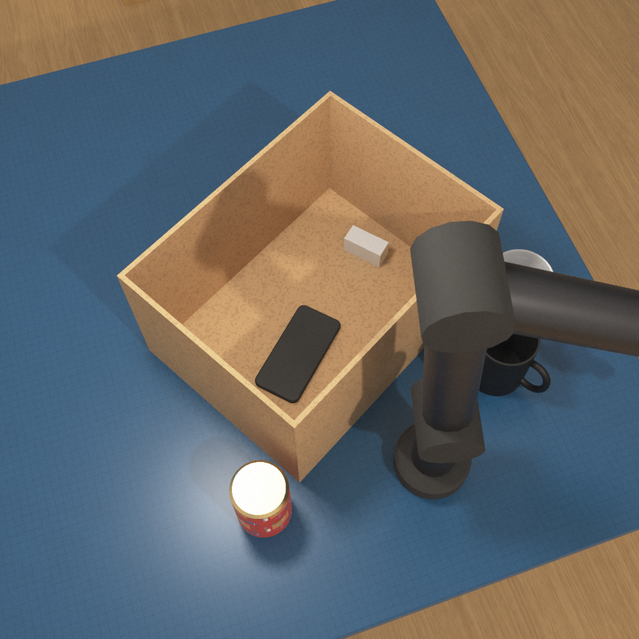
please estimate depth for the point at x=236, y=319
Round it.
126 cm
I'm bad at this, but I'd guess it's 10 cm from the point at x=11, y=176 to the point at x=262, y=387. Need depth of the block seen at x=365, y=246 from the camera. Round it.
128 cm
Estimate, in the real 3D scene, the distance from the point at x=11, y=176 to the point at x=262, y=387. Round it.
57 cm
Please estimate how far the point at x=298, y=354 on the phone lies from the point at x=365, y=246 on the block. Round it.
20 cm
